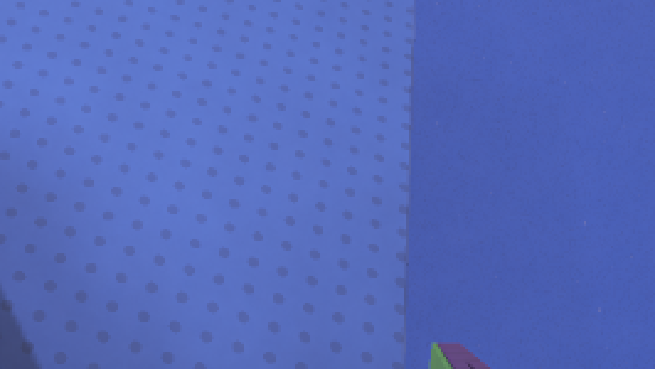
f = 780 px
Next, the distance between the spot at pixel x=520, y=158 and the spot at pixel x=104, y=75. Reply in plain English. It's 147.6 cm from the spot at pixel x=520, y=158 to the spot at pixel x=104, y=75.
I get 147.6 cm.
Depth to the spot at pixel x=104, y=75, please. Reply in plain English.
It's 30.3 cm away.
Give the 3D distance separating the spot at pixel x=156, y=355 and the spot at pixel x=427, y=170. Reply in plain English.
It comes to 137 cm.
